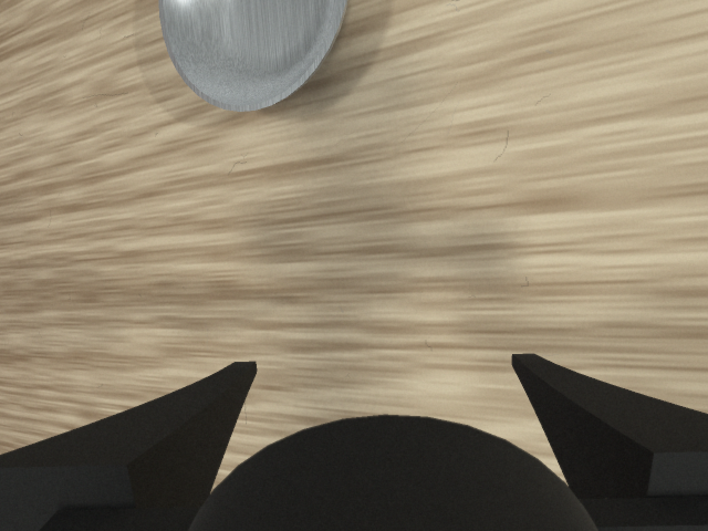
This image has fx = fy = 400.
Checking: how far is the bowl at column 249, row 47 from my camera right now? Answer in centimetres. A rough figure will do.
About 23 centimetres
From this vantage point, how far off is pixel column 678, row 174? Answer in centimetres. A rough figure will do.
About 16 centimetres
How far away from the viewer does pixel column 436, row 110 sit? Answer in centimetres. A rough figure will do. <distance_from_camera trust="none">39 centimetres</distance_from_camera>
About 20 centimetres
